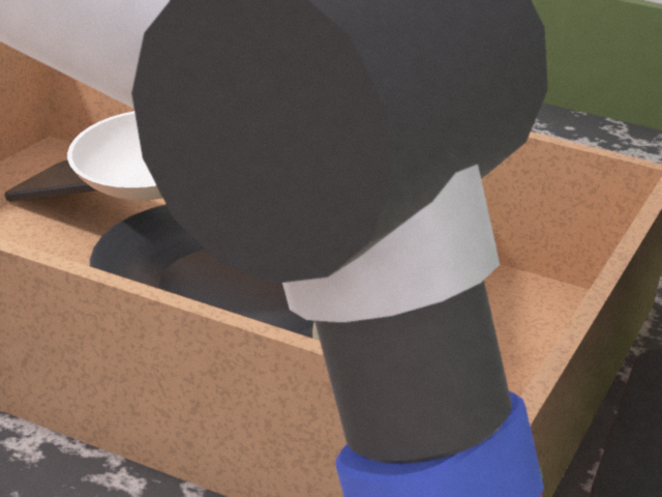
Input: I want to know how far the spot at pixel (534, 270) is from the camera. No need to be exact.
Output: roughly 1.08 m
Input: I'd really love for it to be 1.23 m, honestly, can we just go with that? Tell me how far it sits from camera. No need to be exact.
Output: roughly 1.08 m
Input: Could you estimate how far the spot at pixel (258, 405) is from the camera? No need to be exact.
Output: roughly 0.75 m
